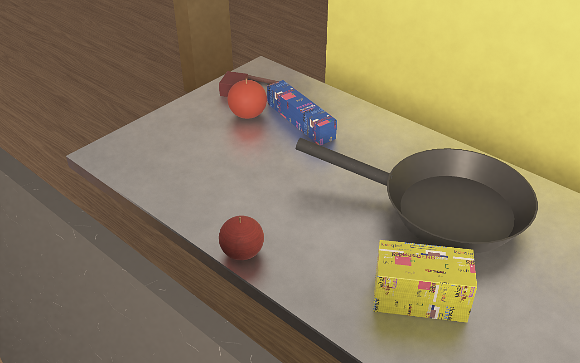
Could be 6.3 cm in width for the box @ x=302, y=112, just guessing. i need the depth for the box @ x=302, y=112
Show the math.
Physical size ≈ 5.7 cm
Edge pixels: (292, 123), (310, 100)
Apparent size = √((310 − 292)² + (123 − 100)²) = 29 px
Focal length ≈ 620 px
Distance from the camera = focal length × physical size / apparent size = 620 × 5.7 / 29 = 121.9 cm
